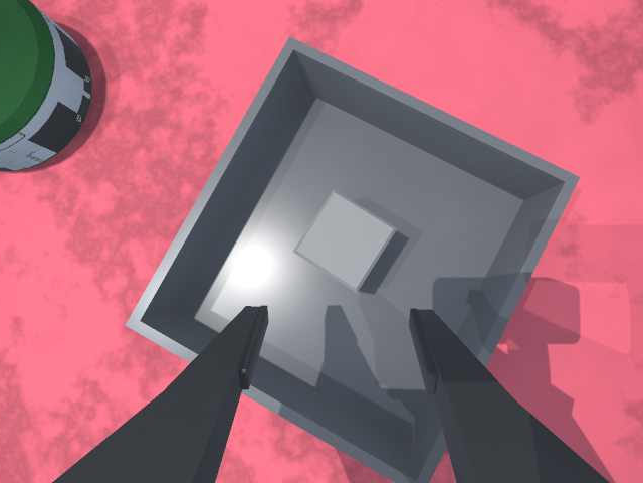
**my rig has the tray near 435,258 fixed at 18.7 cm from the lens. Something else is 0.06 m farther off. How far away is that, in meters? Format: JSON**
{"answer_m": 0.247}

